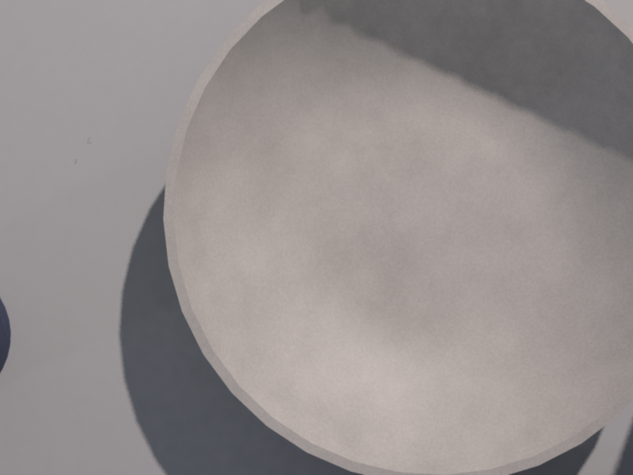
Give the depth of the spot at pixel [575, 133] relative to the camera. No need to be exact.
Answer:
33 cm.
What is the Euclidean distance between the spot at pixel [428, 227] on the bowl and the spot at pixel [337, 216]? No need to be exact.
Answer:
3 cm.
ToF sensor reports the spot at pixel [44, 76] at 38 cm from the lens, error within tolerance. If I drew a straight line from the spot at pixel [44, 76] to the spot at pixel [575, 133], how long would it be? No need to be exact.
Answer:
19 cm.
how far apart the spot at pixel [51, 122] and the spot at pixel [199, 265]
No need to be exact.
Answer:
8 cm.
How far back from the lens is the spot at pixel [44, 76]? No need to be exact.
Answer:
38 cm.
